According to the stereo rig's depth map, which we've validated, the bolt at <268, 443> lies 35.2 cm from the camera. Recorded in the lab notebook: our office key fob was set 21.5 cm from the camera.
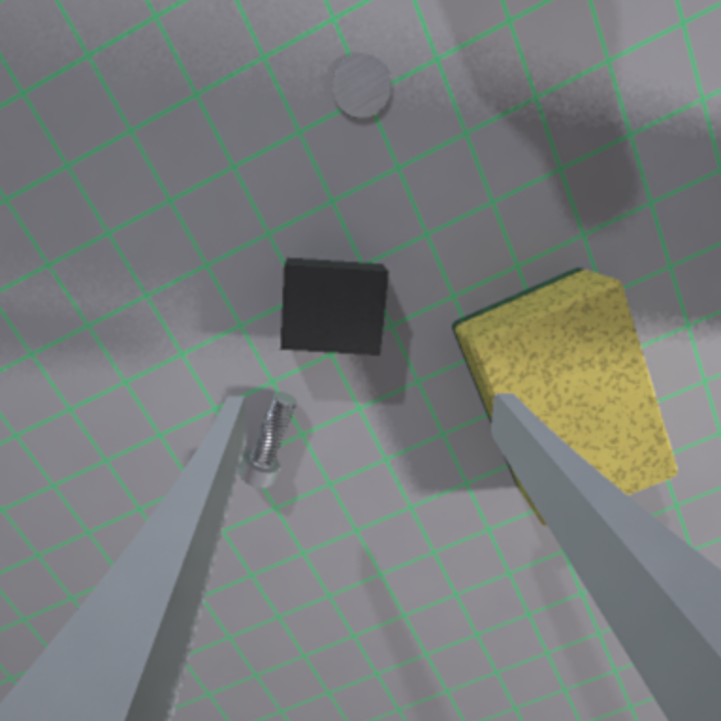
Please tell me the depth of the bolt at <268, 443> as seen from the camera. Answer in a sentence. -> The z-distance from the camera to the bolt at <268, 443> is 35.2 cm.
